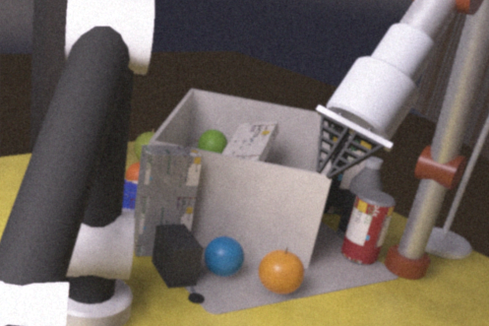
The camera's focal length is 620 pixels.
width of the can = 63 millimeters
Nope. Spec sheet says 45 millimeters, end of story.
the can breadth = 45 millimeters
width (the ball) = 44 millimeters
